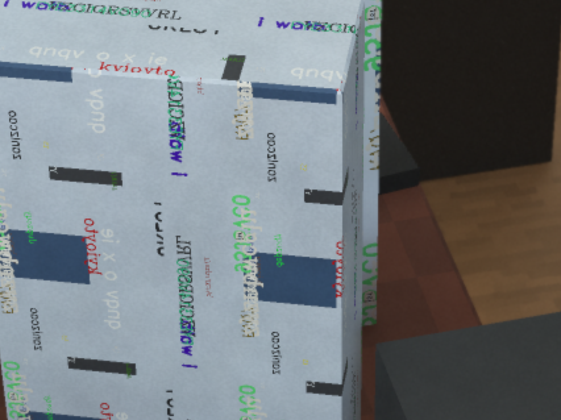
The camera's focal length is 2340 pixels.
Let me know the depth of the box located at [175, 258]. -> 54.8 cm
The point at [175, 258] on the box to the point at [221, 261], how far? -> 1.1 cm
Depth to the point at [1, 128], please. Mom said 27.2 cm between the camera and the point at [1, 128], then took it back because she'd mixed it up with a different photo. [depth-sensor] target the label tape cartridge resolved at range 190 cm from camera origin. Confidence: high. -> 53.1 cm
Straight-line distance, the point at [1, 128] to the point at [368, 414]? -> 18.1 cm
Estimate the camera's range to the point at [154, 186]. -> 53.5 cm
